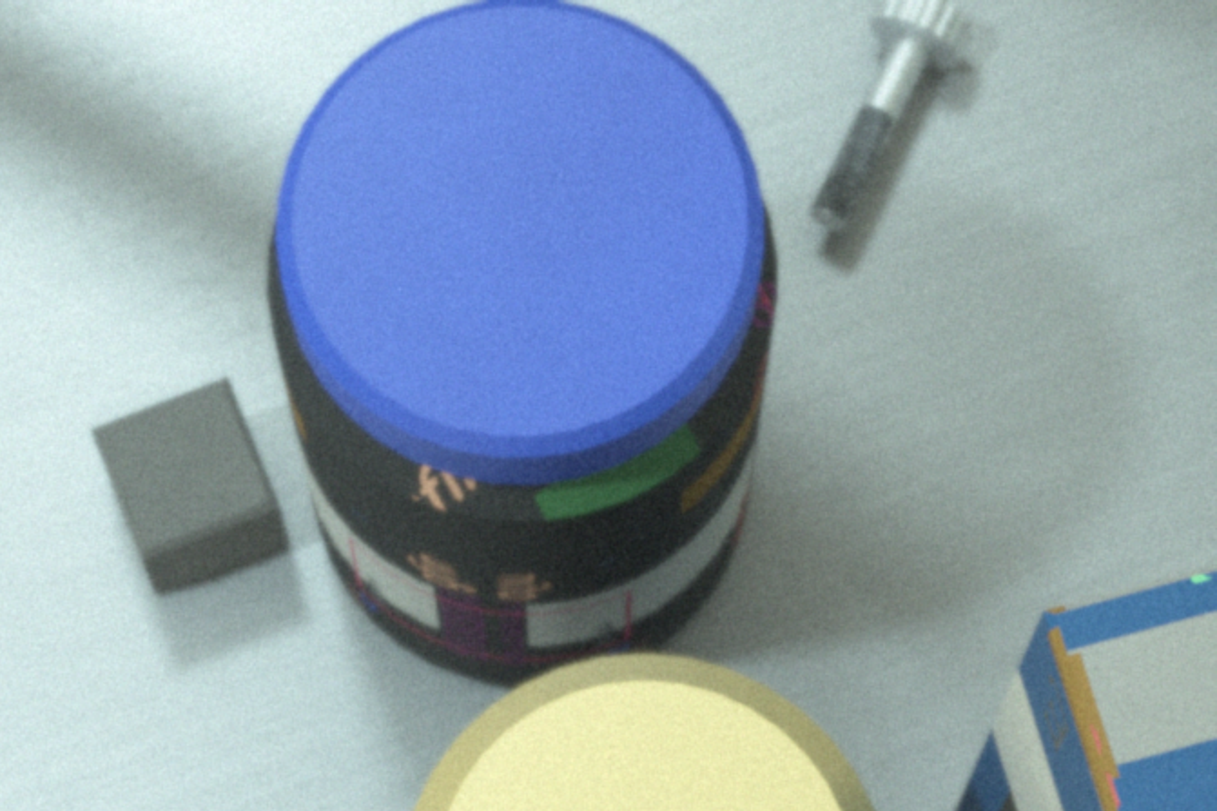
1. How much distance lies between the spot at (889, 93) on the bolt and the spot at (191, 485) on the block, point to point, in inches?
Roughly 4.6 inches.
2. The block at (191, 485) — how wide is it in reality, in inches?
About 0.8 inches.
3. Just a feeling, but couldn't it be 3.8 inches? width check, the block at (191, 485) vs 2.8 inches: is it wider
No
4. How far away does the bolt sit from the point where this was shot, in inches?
Estimated at 22.8 inches.
